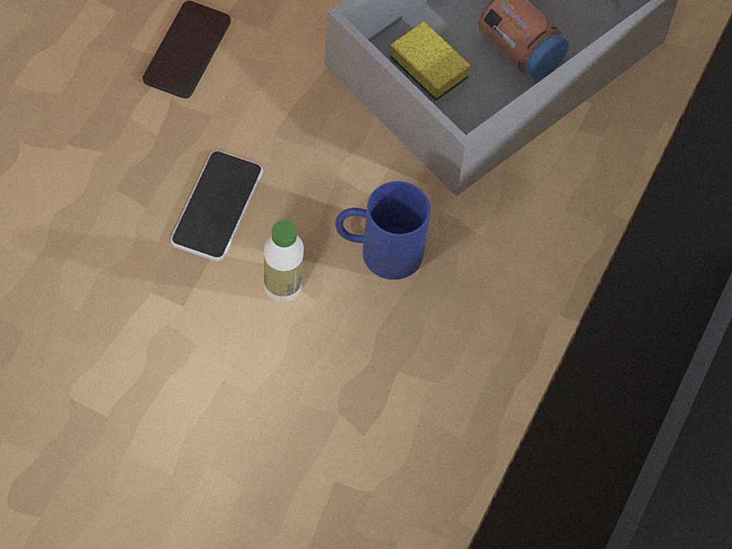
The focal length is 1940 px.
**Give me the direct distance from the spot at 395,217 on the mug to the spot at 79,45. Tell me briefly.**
That's roughly 0.49 m.

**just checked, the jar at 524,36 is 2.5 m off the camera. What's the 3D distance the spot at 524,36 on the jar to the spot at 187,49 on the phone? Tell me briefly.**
0.44 m

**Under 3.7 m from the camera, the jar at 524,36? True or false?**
True.

